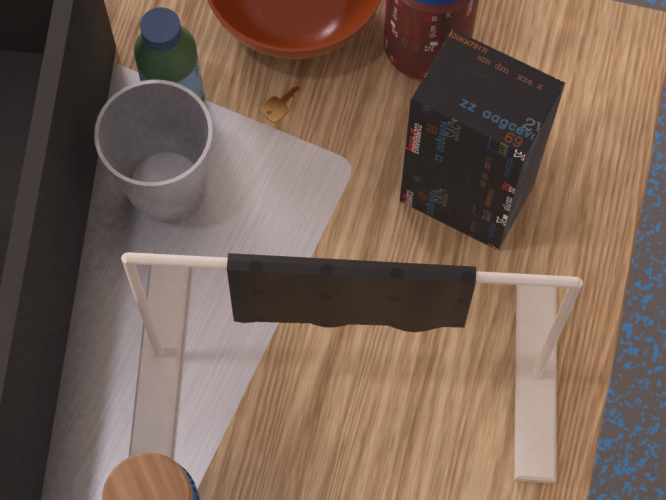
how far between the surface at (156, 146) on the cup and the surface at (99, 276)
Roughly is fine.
11 cm
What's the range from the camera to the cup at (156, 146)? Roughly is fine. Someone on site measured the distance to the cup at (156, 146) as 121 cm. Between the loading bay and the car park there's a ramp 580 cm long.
121 cm
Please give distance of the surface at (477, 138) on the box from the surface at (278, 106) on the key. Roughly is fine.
24 cm
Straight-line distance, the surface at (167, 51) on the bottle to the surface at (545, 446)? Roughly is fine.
41 cm
